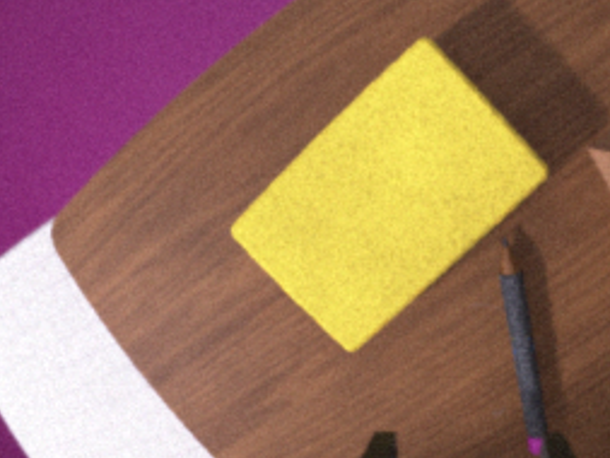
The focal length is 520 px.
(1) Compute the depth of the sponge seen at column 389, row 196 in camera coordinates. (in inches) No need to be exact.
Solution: about 8 inches
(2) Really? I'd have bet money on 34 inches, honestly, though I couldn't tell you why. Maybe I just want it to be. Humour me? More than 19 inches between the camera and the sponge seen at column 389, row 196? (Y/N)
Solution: N
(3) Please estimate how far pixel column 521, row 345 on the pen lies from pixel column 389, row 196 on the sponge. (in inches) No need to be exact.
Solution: about 4 inches
